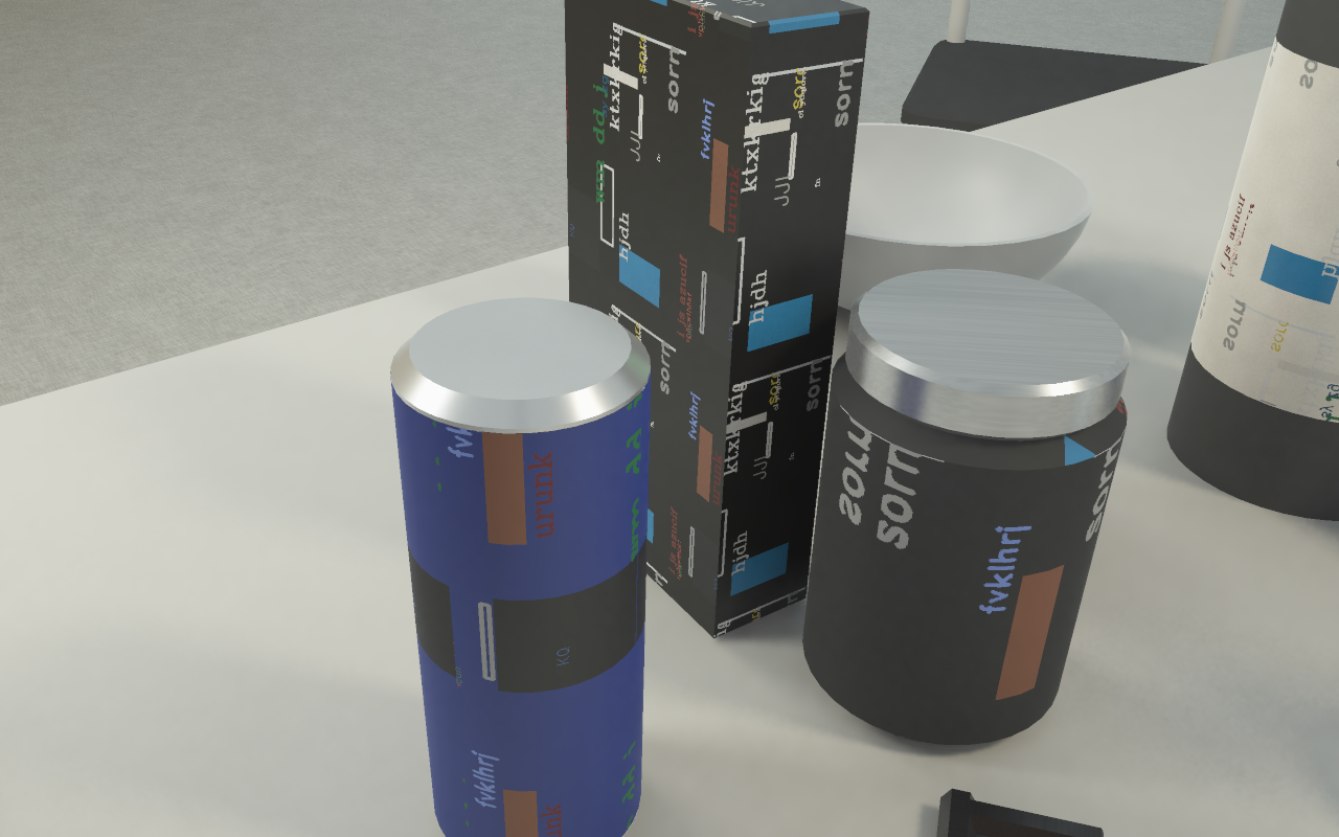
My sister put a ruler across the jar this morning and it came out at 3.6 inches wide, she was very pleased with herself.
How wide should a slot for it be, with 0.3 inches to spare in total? 3.9 inches
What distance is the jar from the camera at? 14.7 inches
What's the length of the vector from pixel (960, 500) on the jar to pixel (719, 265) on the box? 4.3 inches
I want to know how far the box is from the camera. 16 inches
